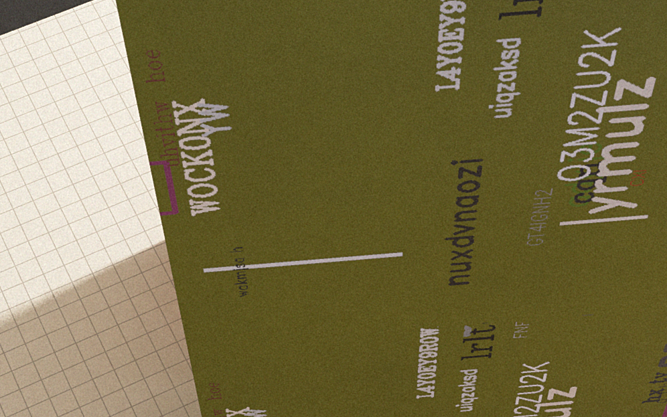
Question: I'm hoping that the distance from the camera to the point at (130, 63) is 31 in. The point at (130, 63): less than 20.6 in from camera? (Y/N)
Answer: Y

